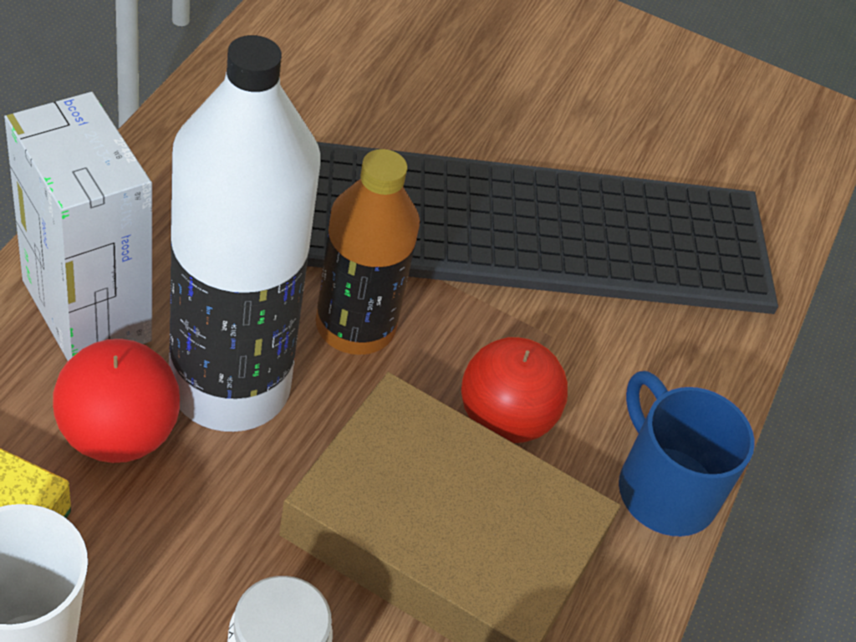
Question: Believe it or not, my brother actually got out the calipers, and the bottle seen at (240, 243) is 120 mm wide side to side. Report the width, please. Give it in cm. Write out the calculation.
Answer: True size ≈ 12.0 cm (your figure)
No estimate is needed, so the answer is 12.0 cm.
